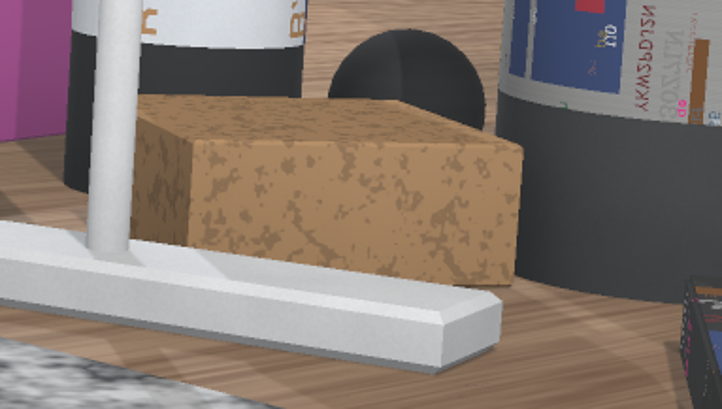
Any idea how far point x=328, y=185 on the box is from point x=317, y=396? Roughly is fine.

4 inches.

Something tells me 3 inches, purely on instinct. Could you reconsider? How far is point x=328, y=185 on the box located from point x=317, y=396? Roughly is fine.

4 inches.

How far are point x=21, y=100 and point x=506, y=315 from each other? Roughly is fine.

10 inches.

